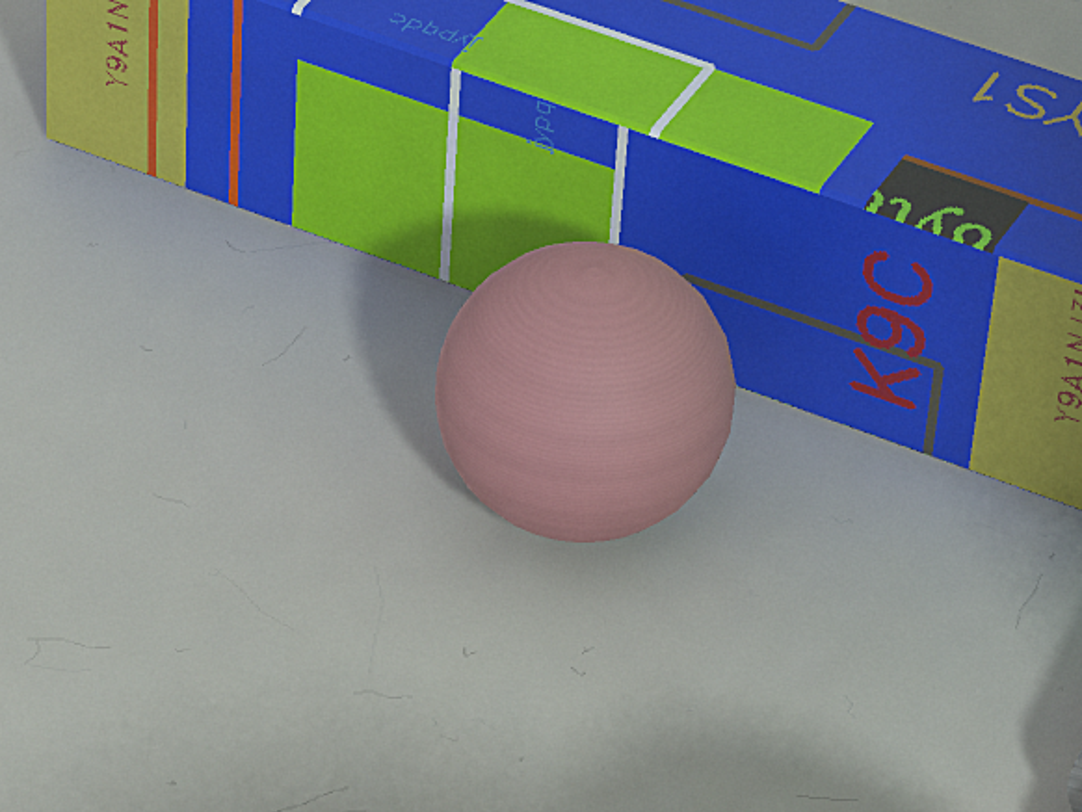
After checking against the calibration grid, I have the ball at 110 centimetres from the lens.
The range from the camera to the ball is 110 centimetres.
